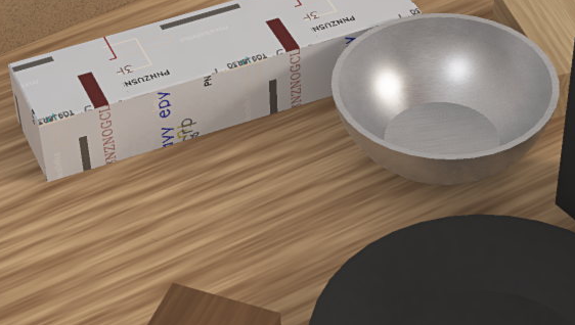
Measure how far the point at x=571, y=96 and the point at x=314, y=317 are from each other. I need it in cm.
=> 14
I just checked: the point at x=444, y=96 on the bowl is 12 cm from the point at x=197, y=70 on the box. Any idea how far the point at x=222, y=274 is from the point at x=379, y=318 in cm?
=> 8
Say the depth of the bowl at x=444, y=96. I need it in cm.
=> 80
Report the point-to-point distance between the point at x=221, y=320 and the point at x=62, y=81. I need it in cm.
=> 17
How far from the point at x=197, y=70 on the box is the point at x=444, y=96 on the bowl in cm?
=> 12
